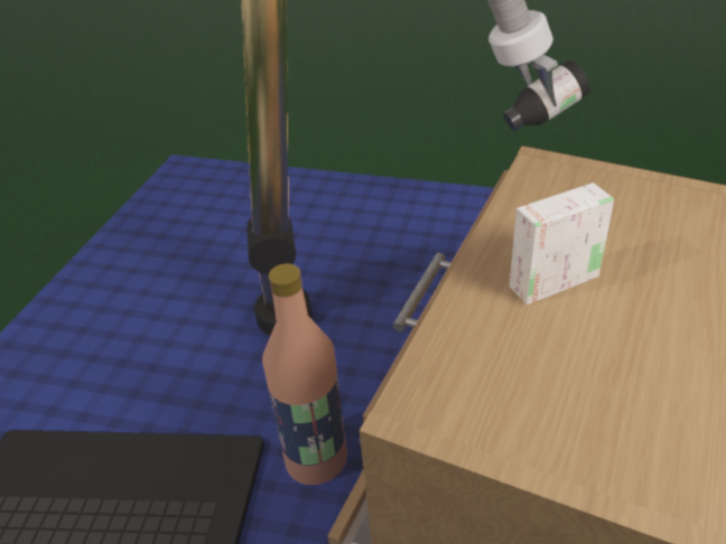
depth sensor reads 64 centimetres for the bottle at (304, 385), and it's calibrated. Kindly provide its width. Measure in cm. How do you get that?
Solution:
Distance ≈ 64.0 cm (from the question)
Endpoints: (267, 380), (335, 367)
Size in pixels = √((335 − 267)² + (380 − 367)²) = 69 px
Focal length ≈ 660 px
True size = distance × size in pixels / focal length = 64.0 × 69 / 660 = 6.7 cm
